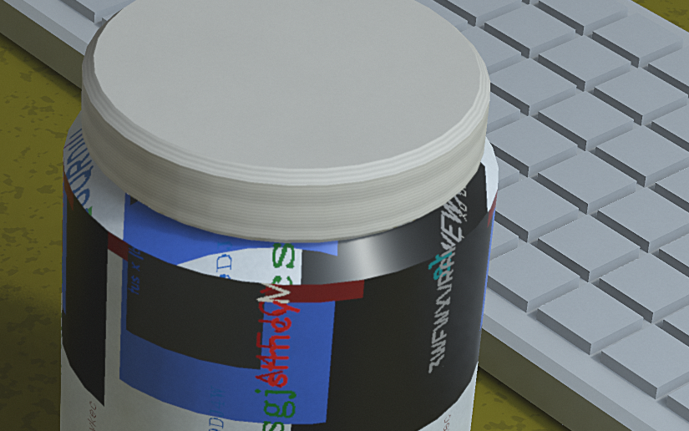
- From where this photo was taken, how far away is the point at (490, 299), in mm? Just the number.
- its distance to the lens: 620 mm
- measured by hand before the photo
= 620
